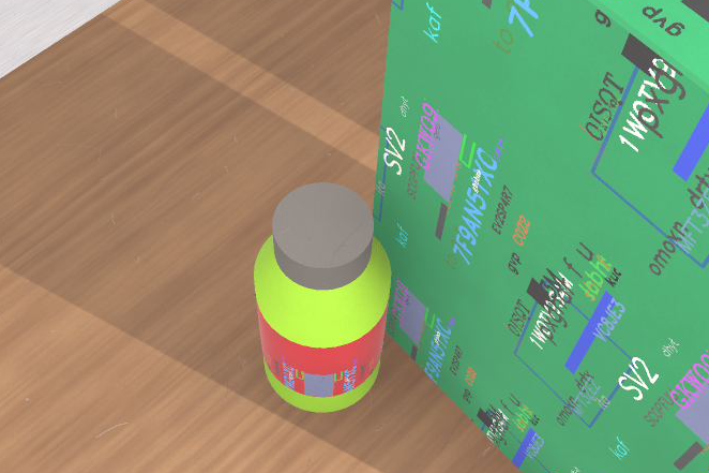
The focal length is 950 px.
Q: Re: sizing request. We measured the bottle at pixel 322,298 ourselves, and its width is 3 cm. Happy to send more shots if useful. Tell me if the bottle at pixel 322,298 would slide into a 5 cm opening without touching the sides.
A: yes
